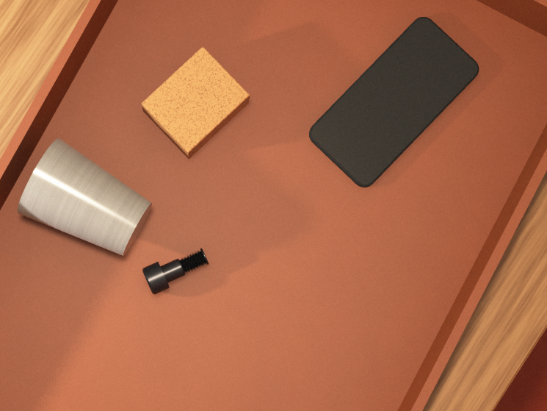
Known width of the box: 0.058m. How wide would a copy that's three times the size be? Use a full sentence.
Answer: It works out to 0.174m.
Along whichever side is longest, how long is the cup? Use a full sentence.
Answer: The longest visible dimension of the cup is 0.077m.
